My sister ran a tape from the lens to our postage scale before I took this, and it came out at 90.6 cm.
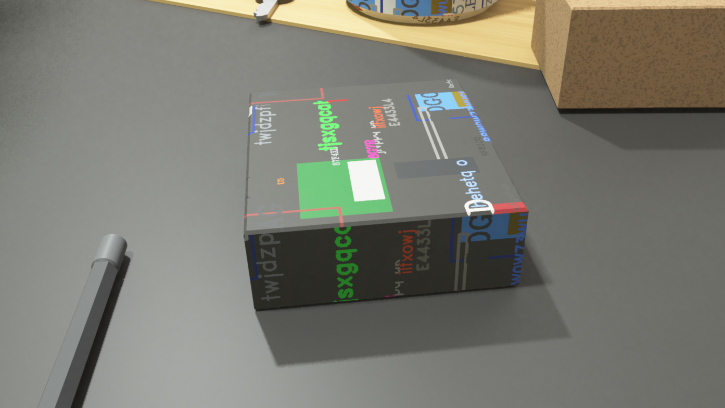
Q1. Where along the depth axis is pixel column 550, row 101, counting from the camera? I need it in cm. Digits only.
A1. 29.7

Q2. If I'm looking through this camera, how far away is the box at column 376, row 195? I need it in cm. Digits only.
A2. 19.3

